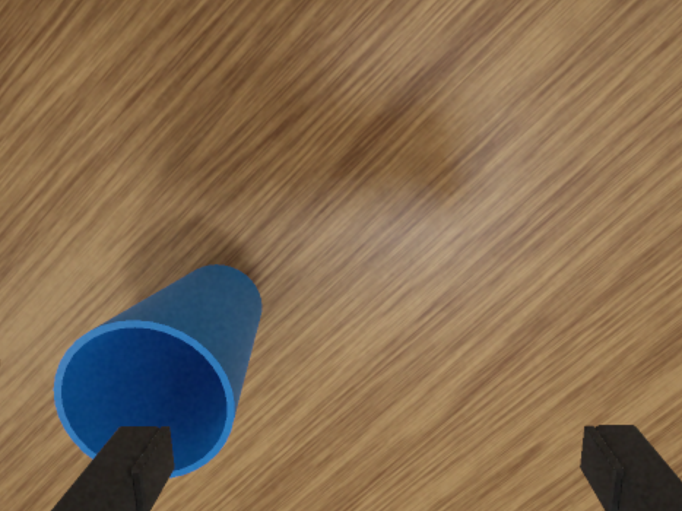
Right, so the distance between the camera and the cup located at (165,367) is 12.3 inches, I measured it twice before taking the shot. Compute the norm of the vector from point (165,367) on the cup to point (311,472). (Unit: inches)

5.6 inches

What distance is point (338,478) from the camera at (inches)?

15.1 inches

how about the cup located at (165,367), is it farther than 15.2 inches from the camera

no

